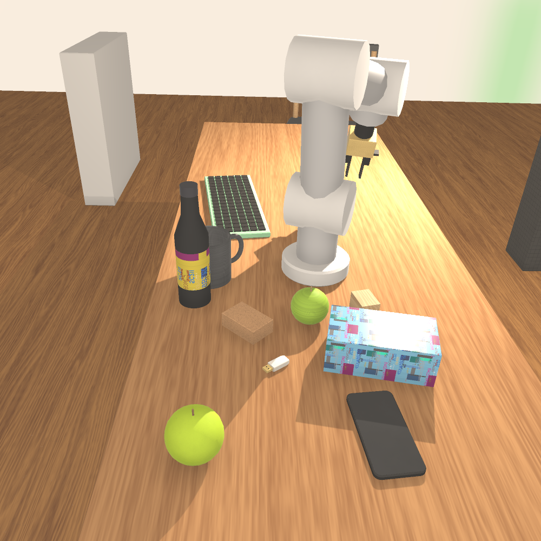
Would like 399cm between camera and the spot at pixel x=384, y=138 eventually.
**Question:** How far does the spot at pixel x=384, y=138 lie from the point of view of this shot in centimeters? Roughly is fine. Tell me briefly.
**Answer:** That's 408cm.

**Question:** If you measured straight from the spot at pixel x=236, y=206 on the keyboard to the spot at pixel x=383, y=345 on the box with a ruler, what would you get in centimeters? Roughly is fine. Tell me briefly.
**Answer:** About 64cm, straight-line.

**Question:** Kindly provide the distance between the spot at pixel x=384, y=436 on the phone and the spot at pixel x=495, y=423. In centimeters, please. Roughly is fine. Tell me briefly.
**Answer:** Looks like 17cm.

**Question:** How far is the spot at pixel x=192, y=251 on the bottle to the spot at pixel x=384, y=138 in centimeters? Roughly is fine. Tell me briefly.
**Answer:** It's about 350cm.

